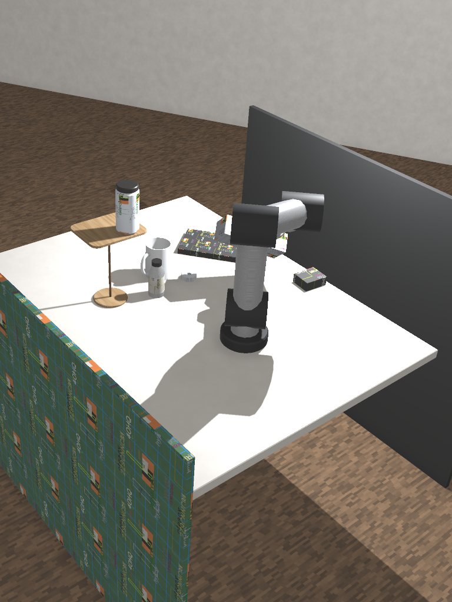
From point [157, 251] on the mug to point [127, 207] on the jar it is 1 ft.
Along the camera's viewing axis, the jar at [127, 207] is 7 ft out.
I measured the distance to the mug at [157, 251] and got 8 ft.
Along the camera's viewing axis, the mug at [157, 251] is 8 ft out.
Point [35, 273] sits 8 ft from the camera.
